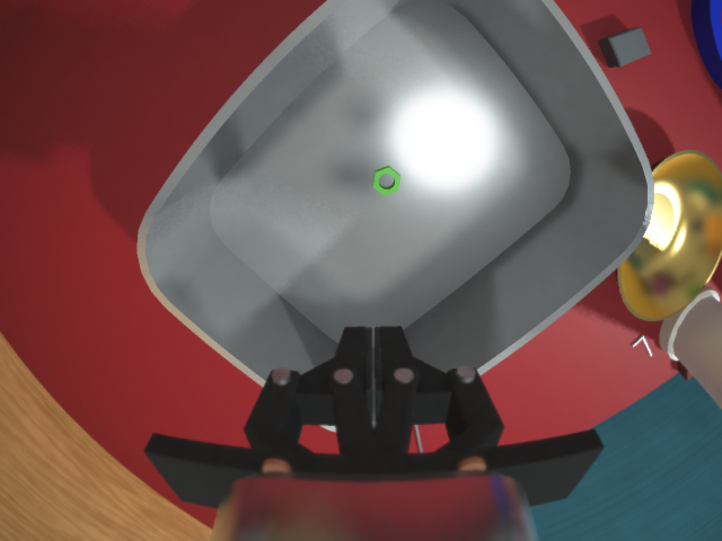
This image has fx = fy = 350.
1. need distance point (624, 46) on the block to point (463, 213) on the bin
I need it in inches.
Close to 6.9 in.
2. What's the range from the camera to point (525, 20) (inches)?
That's 5 in.
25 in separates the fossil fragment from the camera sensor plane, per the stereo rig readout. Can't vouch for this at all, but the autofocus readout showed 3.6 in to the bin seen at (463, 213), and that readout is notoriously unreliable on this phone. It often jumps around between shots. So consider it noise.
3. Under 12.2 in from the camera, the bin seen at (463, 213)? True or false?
True.
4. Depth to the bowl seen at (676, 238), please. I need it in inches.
About 8.9 in.
